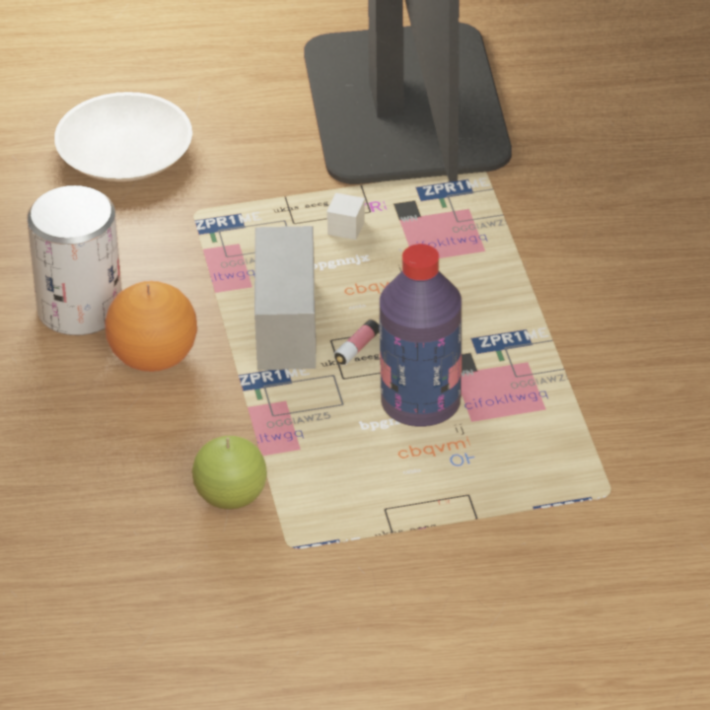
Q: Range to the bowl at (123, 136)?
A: Roughly 2.95 meters.
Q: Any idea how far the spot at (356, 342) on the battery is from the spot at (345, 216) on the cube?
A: Somewhere around 0.15 meters.
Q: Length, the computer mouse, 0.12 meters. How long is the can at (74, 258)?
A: I'd say 0.13 meters.
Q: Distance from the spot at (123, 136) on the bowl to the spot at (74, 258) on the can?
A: 0.28 meters or so.
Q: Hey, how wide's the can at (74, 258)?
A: I'd say 0.07 meters.
